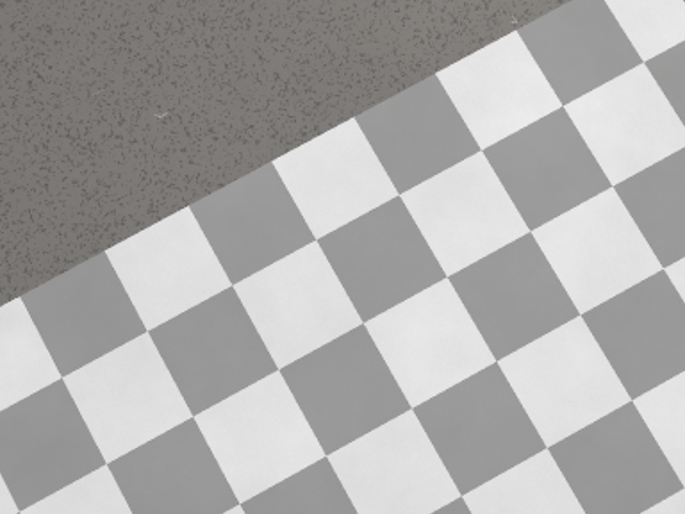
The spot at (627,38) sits 48.7 cm from the camera.
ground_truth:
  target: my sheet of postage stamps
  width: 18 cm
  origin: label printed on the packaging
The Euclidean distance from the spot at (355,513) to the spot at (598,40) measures 22.6 cm.
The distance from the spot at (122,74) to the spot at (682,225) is 24.5 cm.
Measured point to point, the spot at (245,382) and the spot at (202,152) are 10 cm apart.
